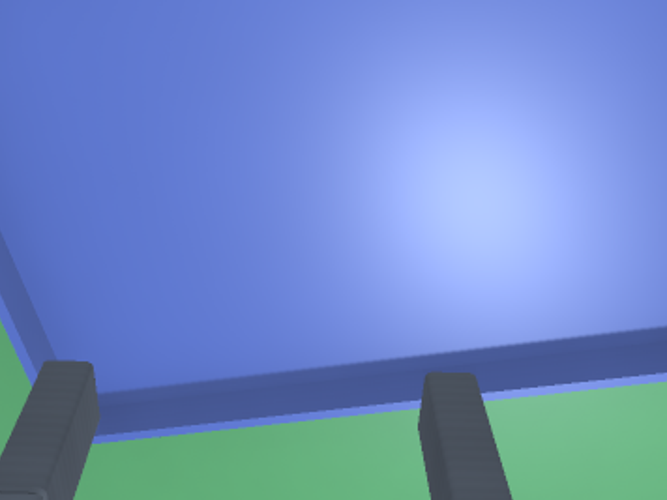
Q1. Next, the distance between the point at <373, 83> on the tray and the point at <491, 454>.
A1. 0.133 metres.

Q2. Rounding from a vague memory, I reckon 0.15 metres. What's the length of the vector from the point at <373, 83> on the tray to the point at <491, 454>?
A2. 0.133 metres.

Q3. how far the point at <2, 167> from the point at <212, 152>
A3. 0.074 metres.

